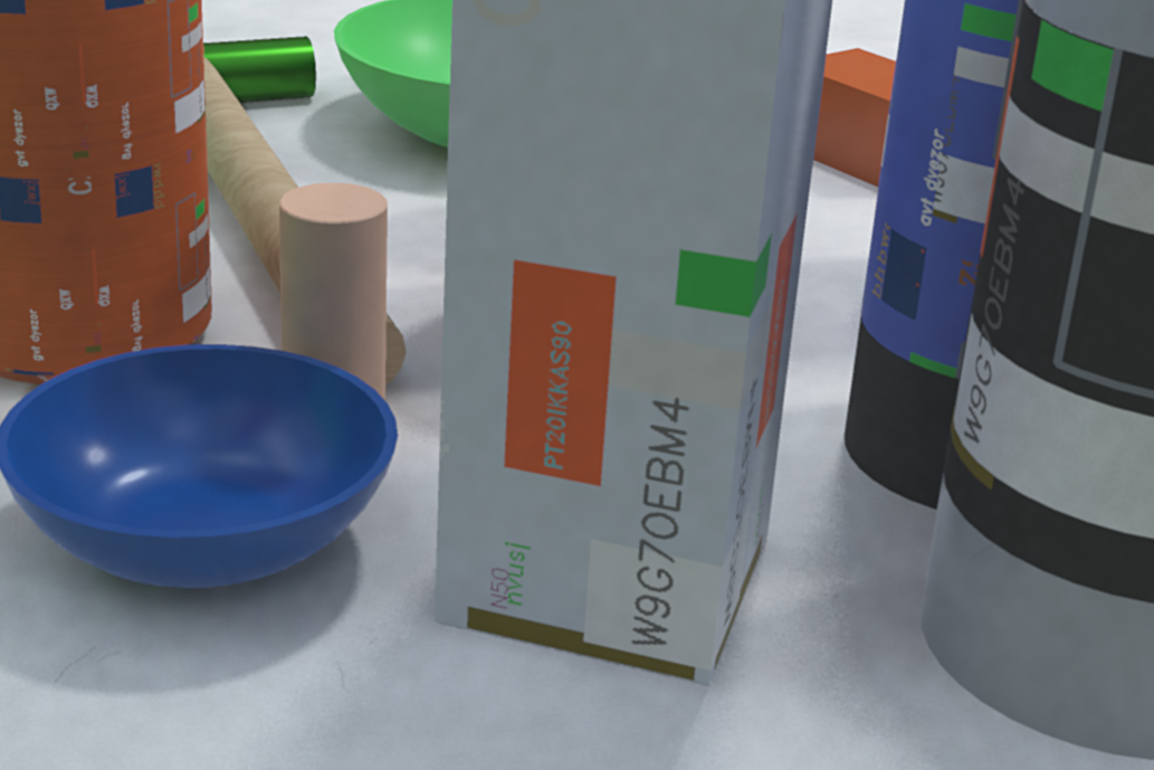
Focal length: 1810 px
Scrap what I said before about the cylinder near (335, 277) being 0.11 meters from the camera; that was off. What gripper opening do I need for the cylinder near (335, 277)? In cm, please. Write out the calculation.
Distance from the camera ≈ 49.6 cm
Edge pixels: (280, 291), (385, 291)
Apparent span = 385 - 280 = 105 px
Physical span = distance from the camera * apparent span / focal length = 49.6 * 105 / 1810 = 2.9 cm
